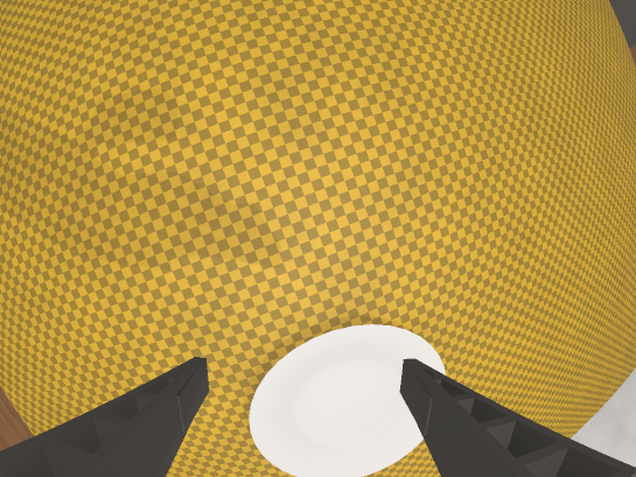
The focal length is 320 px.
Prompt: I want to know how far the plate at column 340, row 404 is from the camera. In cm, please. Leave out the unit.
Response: 30.3

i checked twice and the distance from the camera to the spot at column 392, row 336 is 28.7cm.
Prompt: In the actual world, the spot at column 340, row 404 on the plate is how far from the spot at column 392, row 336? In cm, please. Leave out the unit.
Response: 9.4

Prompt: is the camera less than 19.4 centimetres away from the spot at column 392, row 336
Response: no

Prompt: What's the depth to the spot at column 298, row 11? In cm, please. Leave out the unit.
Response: 24.9

